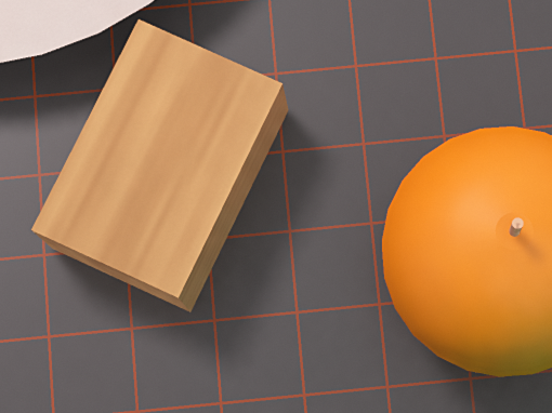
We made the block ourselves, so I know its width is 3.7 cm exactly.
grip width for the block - 3.7 cm
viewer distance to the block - 35.6 cm
